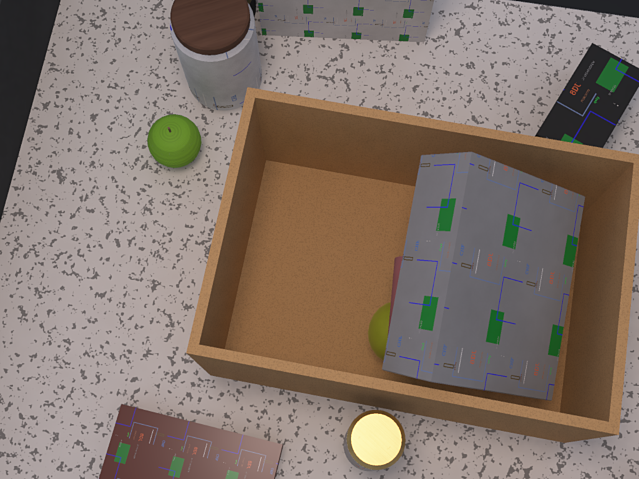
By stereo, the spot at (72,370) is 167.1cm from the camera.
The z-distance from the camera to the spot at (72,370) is 167.1cm.
